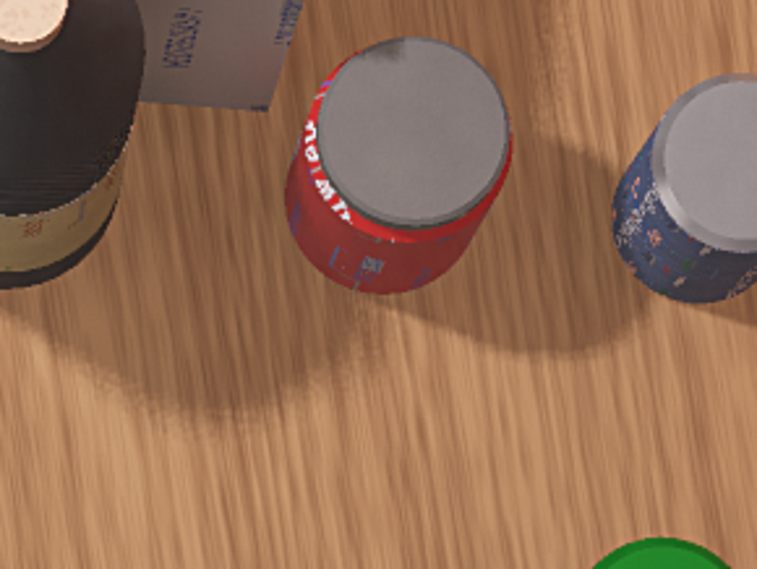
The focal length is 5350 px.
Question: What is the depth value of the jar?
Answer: 1.91 meters

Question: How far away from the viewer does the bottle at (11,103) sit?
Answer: 1.79 meters

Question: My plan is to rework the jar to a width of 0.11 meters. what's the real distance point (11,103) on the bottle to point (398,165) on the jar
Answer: 0.19 meters

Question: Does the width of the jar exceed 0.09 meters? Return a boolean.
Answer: false

